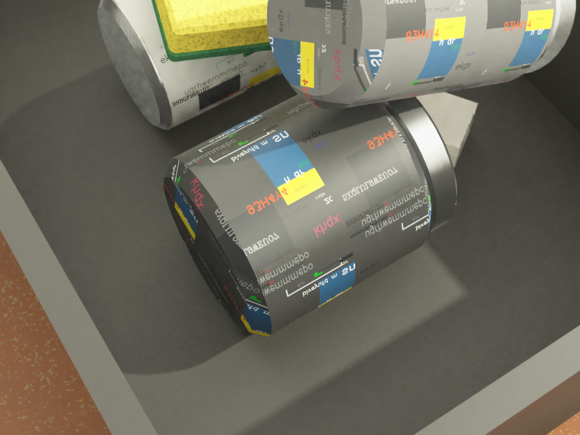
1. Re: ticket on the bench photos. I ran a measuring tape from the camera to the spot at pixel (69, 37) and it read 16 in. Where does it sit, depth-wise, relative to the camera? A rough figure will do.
16 in
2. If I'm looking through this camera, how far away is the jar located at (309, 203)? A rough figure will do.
11 in
